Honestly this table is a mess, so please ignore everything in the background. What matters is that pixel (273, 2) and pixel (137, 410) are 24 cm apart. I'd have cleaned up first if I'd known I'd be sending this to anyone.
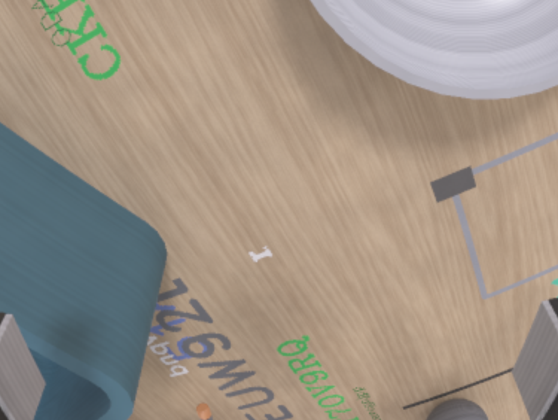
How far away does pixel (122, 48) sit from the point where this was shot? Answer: 17 cm
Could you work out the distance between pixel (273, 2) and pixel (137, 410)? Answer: 24 cm
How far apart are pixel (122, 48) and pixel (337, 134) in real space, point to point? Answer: 8 cm
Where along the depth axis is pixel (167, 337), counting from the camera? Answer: 25 cm
